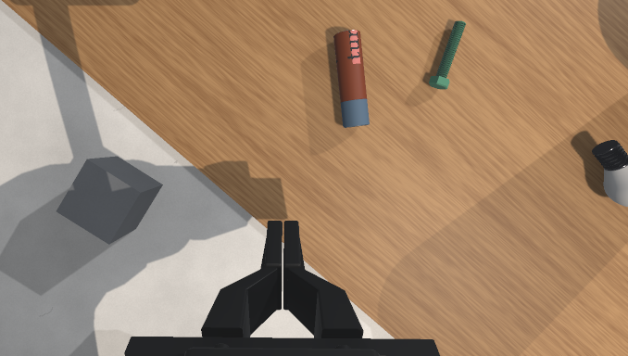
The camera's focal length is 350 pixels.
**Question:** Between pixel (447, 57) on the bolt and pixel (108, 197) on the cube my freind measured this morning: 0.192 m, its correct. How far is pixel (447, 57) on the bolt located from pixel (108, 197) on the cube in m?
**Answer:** 0.192

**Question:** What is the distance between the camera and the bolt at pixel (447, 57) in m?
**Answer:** 0.196

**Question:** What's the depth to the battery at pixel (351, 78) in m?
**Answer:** 0.186

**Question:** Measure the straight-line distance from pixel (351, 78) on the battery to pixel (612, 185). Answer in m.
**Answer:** 0.15

